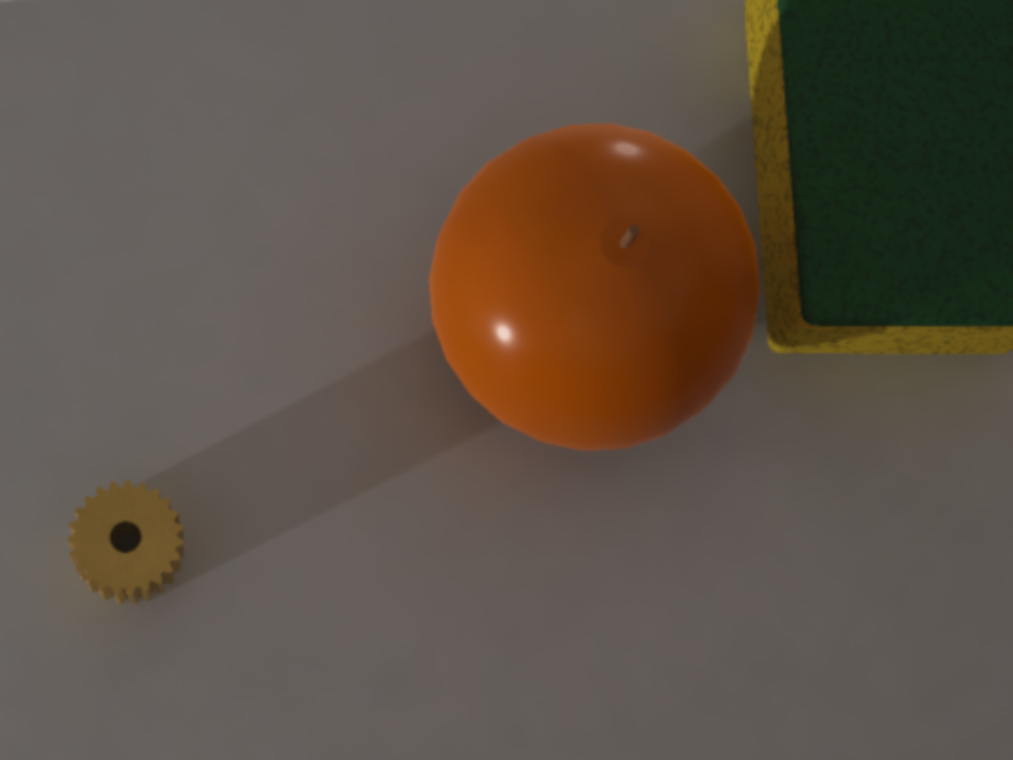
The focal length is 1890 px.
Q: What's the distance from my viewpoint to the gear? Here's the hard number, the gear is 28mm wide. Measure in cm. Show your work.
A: Actual span = 2.8 cm (as stated)
Edges: (68, 542), (182, 542)
Span in the image = 182 - 68 = 114 px
Distance = focal length × actual span / span in the image = 1890 × 2.8 / 114 = 46.4 cm
